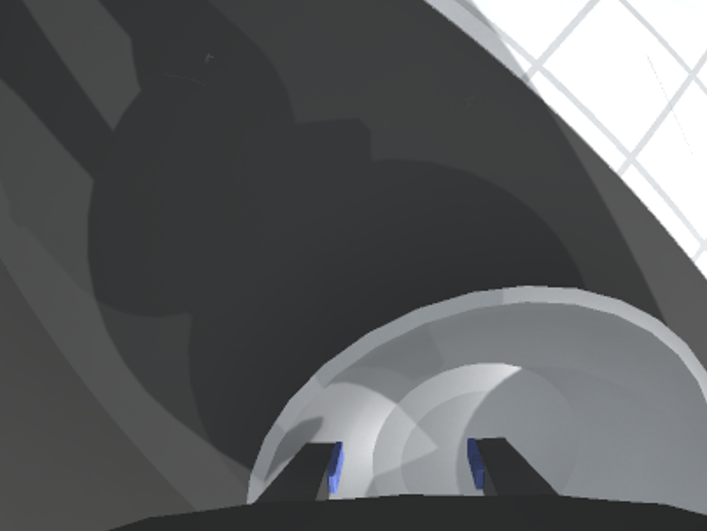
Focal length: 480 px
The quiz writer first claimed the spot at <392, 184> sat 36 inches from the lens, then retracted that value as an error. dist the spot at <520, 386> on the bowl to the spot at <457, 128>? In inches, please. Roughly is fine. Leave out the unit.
3
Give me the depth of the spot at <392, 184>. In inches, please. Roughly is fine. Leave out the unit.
5
